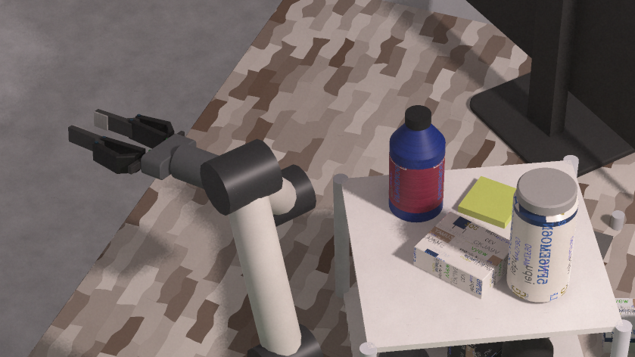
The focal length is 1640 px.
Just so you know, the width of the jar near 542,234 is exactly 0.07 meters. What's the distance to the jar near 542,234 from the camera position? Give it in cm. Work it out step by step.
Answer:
True size ≈ 7.0 cm (from the question)
Opposite edges: (510, 231), (573, 238)
Apparent size = √((573 - 510)² + (238 - 231)²) = 63 px
Distance = focal length · true size / apparent size = 1640 · 7.0 / 63 = 182.2 cm
